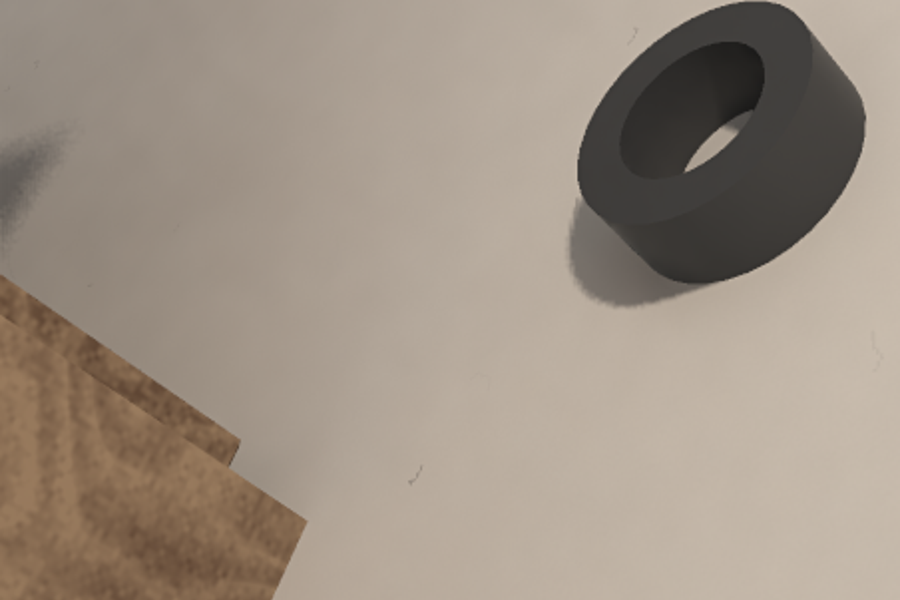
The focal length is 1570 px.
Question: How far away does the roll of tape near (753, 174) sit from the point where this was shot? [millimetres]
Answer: About 268 millimetres

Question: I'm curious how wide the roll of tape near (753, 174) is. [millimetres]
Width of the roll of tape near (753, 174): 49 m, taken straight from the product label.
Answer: About 49 millimetres, going by the photo. Is 49 m a typo?

